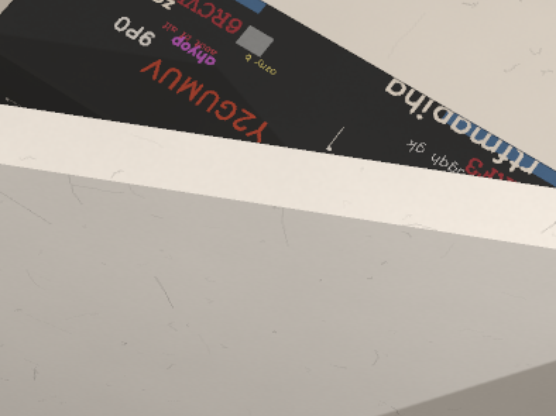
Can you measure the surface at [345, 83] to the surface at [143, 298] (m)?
0.147 m
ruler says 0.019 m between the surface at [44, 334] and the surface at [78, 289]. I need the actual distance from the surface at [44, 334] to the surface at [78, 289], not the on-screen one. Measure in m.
0.019 m
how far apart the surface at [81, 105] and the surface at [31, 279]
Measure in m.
0.138 m
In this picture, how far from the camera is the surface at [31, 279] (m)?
0.283 m
